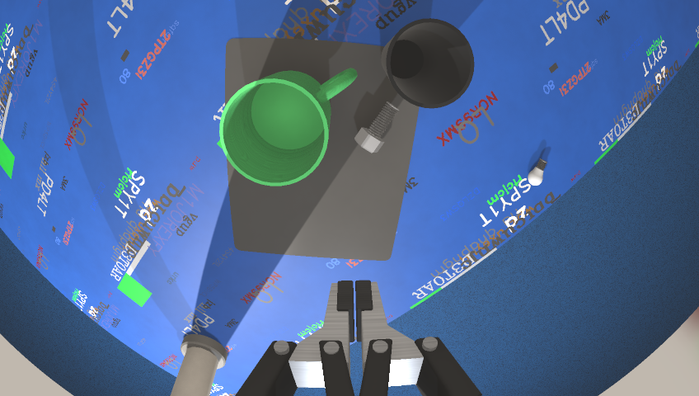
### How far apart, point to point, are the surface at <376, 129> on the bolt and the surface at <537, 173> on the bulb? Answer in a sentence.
It comes to 0.212 m.

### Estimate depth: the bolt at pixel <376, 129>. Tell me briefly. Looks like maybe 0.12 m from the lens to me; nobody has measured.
Approximately 0.304 m.

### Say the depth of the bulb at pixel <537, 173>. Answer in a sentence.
It's 0.336 m away.

